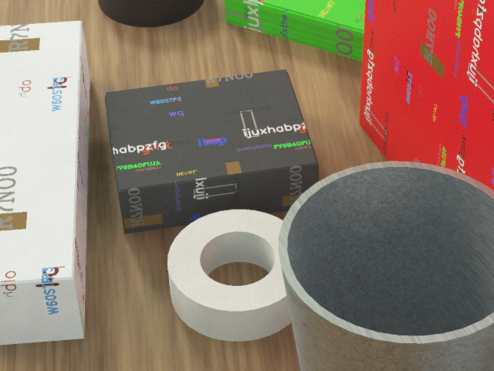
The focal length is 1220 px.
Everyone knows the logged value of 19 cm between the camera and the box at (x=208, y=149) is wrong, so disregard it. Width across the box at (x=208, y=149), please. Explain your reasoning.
Depth: about 55.6 cm
Edge pixels: (113, 163), (308, 135)
Size in pixels = sqrt((308 - 113)^2 + (163 - 135)^2) = 197 px
Actual size = depth * size in pixels / focal length = 55.6 * 197 / 1220 = 9.0 cm
